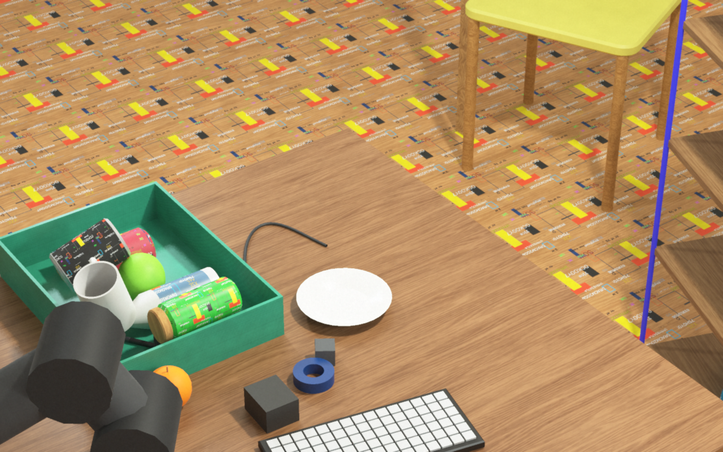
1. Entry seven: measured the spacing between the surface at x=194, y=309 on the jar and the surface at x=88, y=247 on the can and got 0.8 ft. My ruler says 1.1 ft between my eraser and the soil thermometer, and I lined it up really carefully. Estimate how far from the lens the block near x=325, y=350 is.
9.3 ft.
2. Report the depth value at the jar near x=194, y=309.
9.2 ft.
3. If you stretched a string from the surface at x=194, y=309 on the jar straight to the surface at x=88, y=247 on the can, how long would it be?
0.8 ft.
